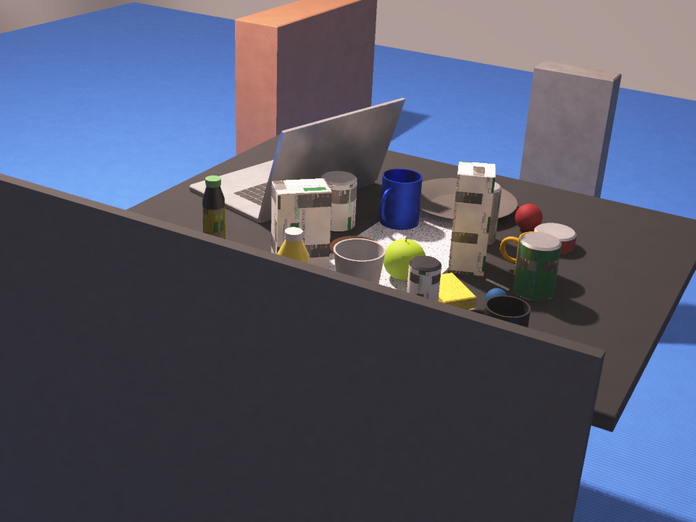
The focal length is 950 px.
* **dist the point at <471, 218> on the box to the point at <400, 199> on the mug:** 23 centimeters
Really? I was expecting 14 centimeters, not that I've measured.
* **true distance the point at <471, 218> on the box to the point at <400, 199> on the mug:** 23 centimeters
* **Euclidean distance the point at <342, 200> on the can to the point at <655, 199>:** 281 centimeters
